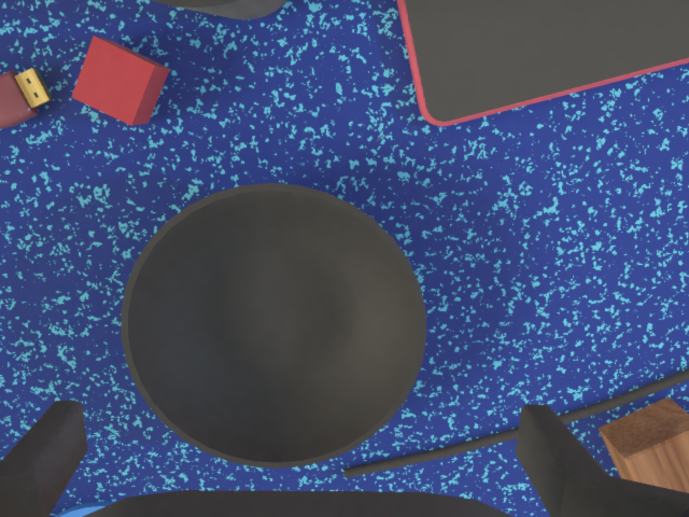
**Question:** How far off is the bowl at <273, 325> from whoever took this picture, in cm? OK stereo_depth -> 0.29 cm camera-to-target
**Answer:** Roughly 27.8 cm. The 0.29 cm figure must have the wrong number or unit.

